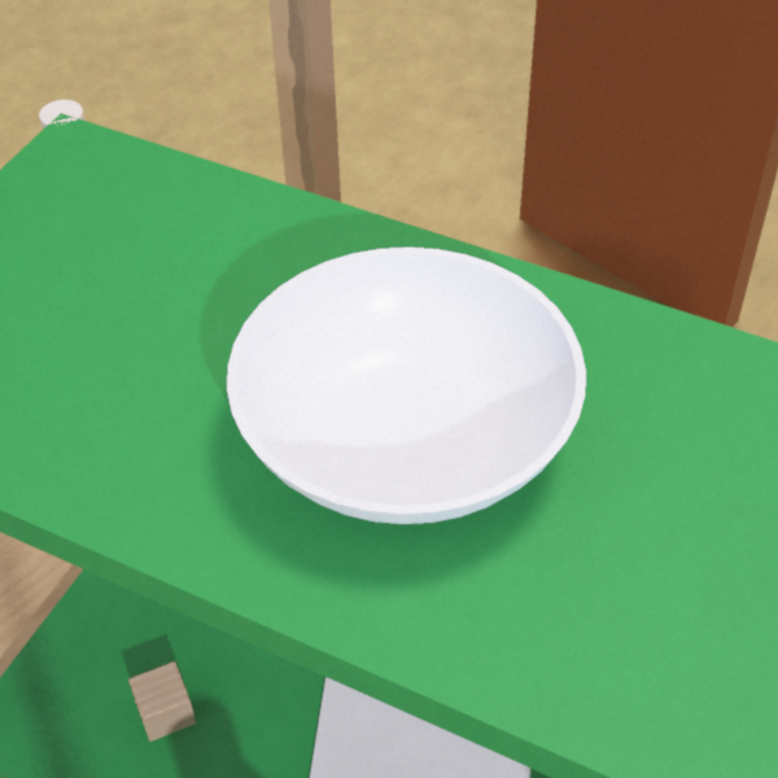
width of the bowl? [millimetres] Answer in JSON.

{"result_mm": 117}

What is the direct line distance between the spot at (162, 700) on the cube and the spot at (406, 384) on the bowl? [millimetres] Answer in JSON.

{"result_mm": 279}

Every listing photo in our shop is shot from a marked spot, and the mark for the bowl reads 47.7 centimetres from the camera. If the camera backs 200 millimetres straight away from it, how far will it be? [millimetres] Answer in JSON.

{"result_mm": 677}

